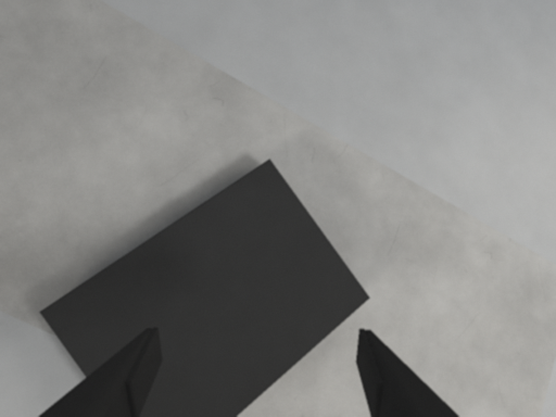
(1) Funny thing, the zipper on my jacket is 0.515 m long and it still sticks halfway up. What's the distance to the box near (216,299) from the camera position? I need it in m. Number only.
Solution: 0.217
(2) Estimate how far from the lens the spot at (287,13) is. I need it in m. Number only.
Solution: 0.286
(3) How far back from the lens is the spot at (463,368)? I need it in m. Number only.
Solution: 0.269
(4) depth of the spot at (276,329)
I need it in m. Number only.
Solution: 0.222
